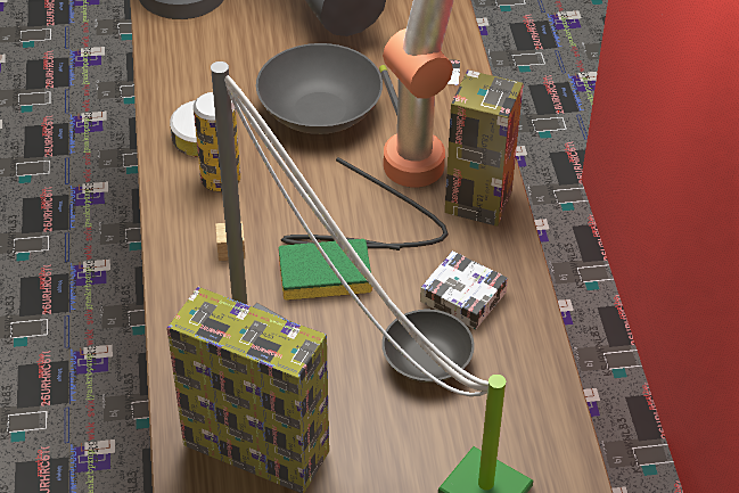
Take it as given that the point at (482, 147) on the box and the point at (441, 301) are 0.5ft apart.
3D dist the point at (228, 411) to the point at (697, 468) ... 2.7ft
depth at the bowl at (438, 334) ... 4.6ft
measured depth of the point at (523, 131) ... 8ft
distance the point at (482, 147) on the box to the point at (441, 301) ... 0.5ft
